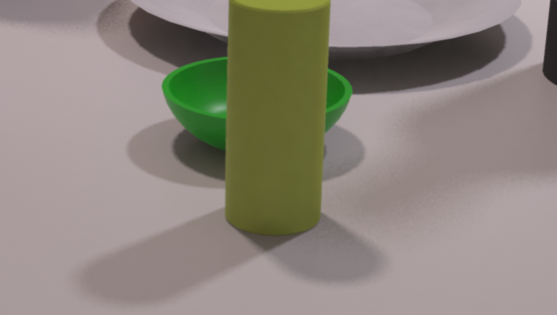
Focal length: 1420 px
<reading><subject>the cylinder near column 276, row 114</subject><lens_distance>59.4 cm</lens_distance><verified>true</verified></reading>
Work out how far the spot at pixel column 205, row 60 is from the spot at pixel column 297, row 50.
16.4 cm

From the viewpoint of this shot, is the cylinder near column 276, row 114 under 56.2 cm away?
No

